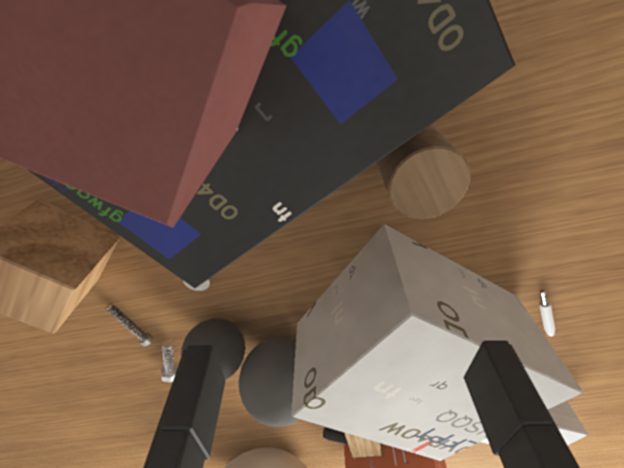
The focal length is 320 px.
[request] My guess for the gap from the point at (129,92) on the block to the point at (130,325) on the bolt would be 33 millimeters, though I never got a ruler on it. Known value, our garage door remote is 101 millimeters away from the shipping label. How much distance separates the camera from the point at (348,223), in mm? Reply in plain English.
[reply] 190 millimeters, roughly.
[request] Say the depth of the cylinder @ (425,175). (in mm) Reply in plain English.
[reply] 124 millimeters or so.
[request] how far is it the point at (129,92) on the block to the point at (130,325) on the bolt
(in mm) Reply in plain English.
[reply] About 246 millimeters.
